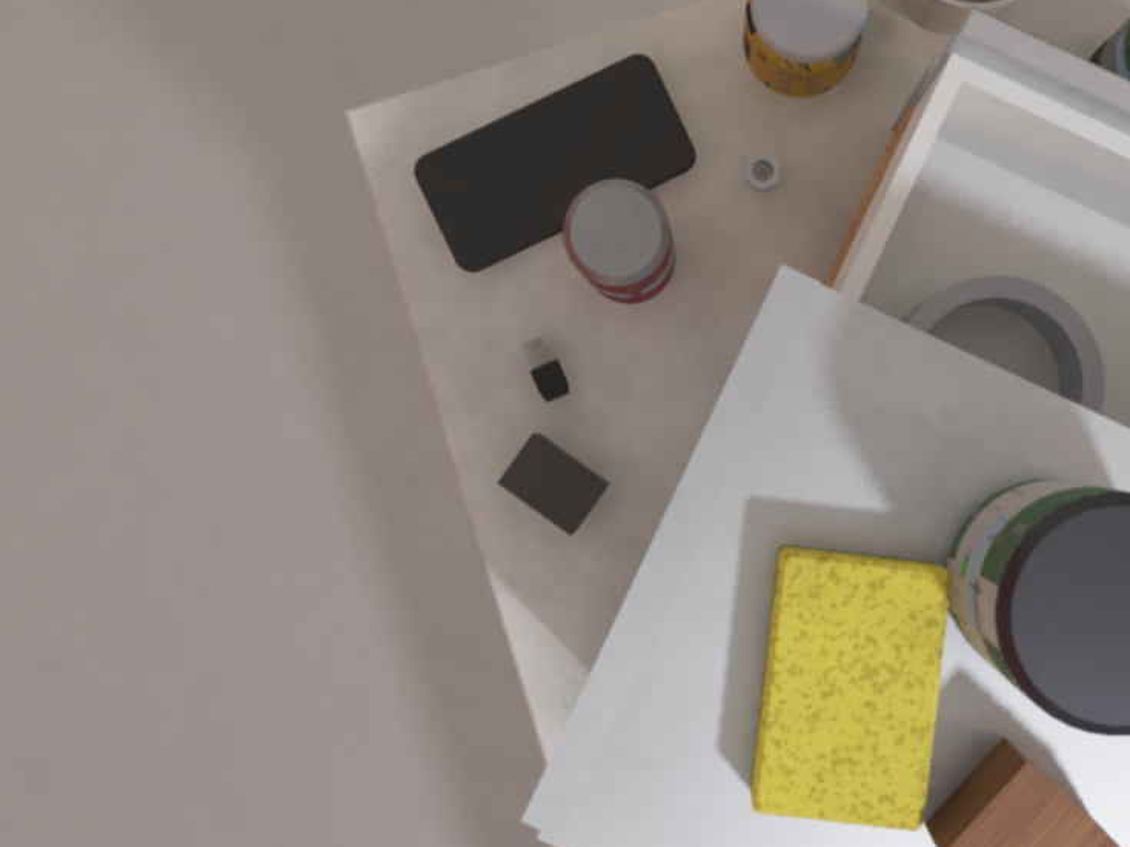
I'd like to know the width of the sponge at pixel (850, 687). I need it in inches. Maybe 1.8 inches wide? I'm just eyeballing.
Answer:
Approx. 2.4 inches
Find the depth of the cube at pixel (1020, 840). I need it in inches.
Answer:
Approx. 21.5 inches
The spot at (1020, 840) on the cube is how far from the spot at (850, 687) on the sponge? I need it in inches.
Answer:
Approx. 3 inches
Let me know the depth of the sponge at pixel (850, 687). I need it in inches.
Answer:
Approx. 22 inches
